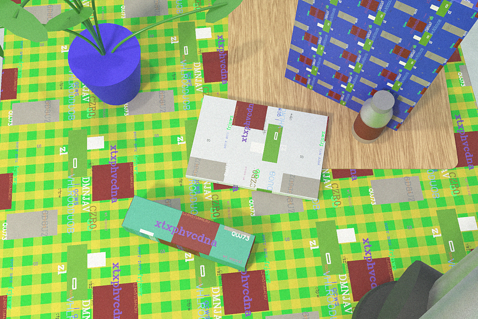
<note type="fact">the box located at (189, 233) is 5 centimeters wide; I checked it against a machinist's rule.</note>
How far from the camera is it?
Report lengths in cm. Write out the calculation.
True size = 5.0 cm (as stated)
Endpoints: (182, 250), (194, 215)
Size in the image = √((194 - 182)² + (250 - 215)²) = 37 px
Focal length ≈ 540 px
Distance from the camera = focal length × true size / size in the image = 540 × 5.0 / 37 = 73.0 cm
